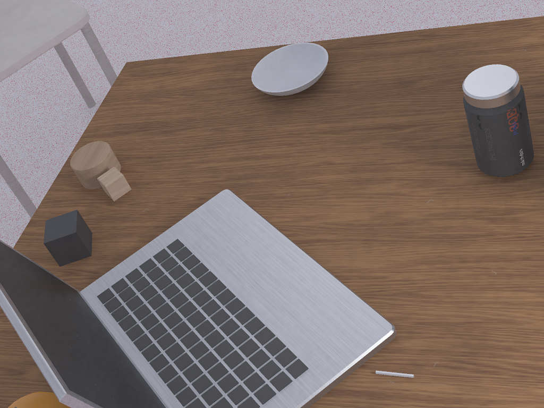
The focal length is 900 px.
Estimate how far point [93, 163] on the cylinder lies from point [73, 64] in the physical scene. As the crow flies, point [93, 163] on the cylinder to point [73, 64] is 68 inches.
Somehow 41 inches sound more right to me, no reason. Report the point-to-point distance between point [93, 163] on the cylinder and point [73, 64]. The distance from point [93, 163] on the cylinder to point [73, 64] is 68 inches.
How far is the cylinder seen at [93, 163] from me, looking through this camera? The depth of the cylinder seen at [93, 163] is 45 inches.
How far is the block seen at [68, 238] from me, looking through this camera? The block seen at [68, 238] sits 41 inches from the camera.
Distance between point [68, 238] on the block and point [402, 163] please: Straight-line distance, point [68, 238] on the block to point [402, 163]: 16 inches.
